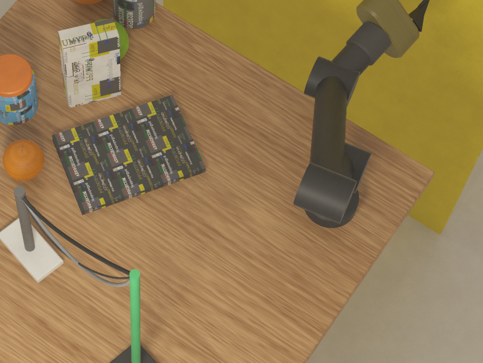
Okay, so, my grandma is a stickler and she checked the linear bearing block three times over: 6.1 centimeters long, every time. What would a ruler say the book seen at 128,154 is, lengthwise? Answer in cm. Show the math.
Depth ~ 229.6 cm
Endpoints: (66, 175), (189, 132)
Span in the image = sqrt((189 - 66)**2 + (175 - 132)**2) = 130 px
Focal length ~ 1390 px
Real span = depth * span in the image / focal length = 229.6 * 130 / 1390 = 21.5 cm
